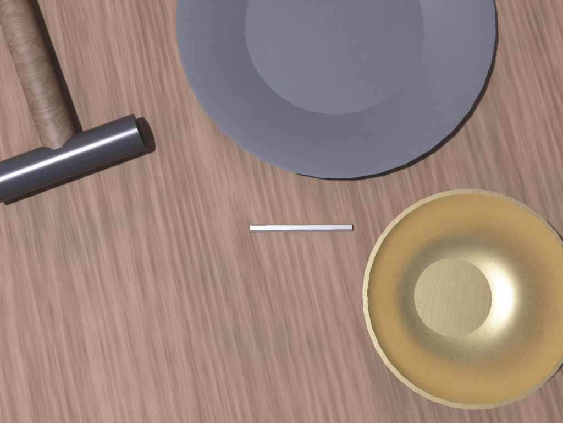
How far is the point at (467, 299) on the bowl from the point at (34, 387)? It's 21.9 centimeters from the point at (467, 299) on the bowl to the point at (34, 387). 21.9 centimeters
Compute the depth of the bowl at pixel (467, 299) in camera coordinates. 36.1 centimeters
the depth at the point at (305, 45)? 37.5 centimeters
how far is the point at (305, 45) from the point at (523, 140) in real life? 12.3 centimeters
